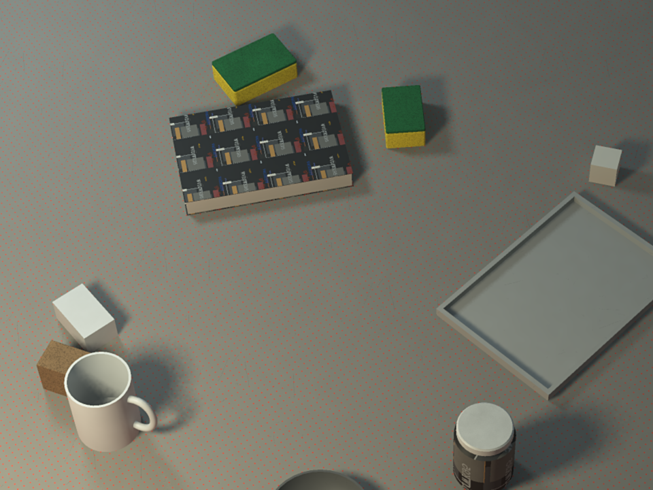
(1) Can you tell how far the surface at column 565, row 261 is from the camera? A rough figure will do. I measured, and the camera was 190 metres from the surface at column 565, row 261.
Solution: Roughly 2.6 metres. The 190 metres figure must have the wrong number or unit.
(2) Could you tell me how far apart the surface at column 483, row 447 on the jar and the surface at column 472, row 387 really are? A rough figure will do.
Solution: 0.2 metres
